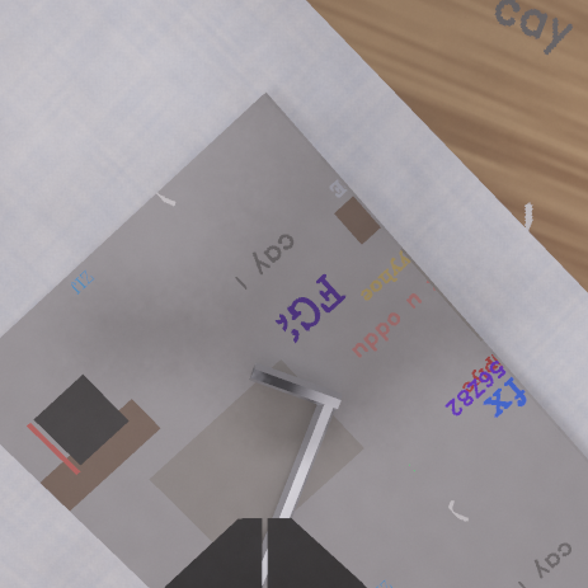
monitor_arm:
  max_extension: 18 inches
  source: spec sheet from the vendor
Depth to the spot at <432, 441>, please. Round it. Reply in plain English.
Relative to the camera, the spot at <432, 441> sits at a depth of 6 inches.
